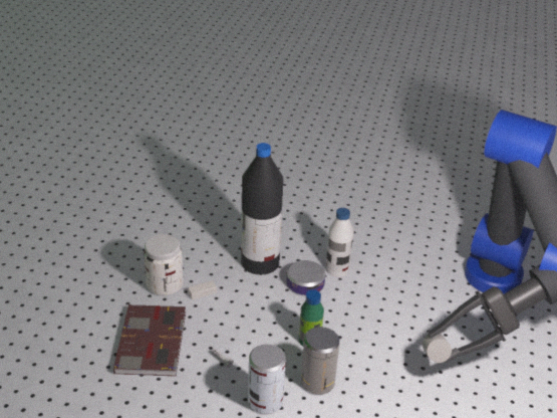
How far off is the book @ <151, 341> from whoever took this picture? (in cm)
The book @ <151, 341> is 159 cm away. 159 cm
